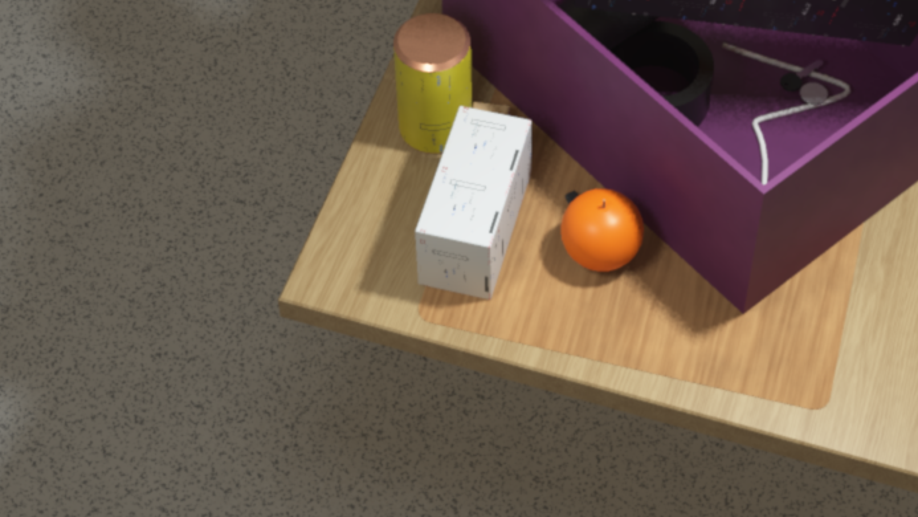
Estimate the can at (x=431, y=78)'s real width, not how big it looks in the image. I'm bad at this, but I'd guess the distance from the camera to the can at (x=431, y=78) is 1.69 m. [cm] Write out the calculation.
Distance ≈ 172.4 cm
Endpoints: (396, 85), (470, 81)
Size in the image = √((470 - 396)² + (85 - 81)²) = 74 px
Focal length ≈ 2000 px
Real size = distance · size in the image / focal length = 172.4 · 74 / 2000 = 6.4 cm
